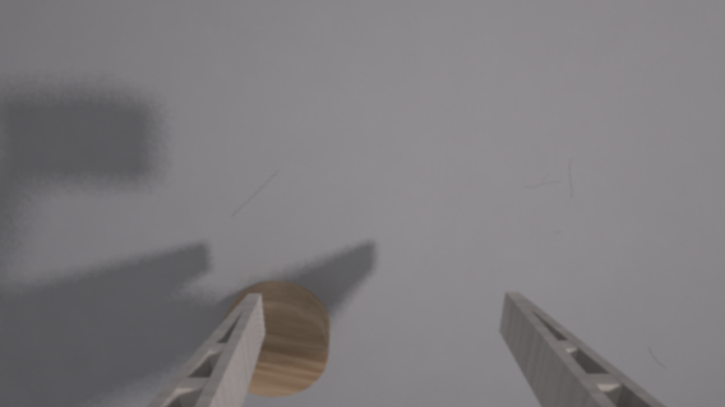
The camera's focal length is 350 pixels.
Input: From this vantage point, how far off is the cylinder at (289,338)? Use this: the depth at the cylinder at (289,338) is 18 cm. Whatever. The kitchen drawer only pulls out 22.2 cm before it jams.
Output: 18 cm
